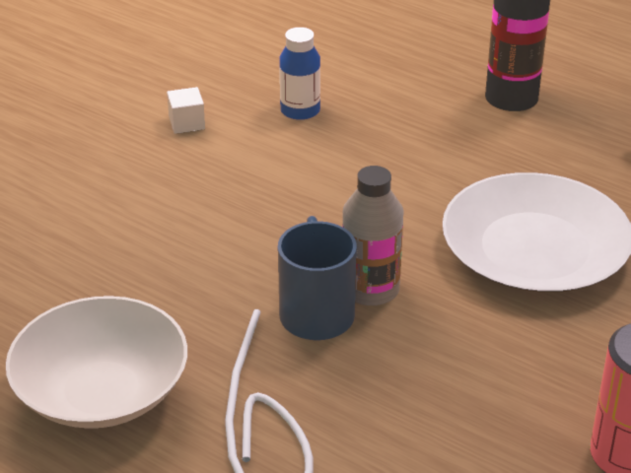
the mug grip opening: 0.068 m
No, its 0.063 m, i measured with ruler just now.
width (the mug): 0.063 m
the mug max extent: 0.1 m
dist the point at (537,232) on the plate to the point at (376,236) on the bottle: 0.195 m
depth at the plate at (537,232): 1.253 m
